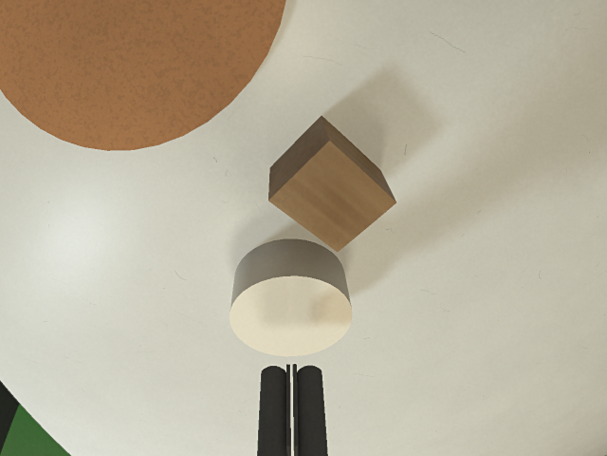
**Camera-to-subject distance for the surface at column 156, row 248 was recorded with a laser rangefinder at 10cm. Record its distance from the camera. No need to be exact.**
10cm.

